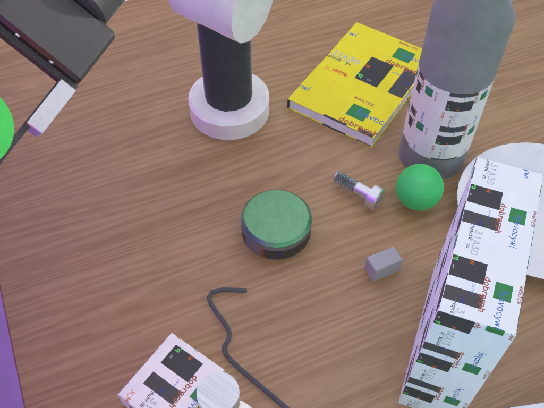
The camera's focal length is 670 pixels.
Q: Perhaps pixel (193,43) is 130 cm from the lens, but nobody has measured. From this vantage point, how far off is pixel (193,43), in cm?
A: 103.1 cm
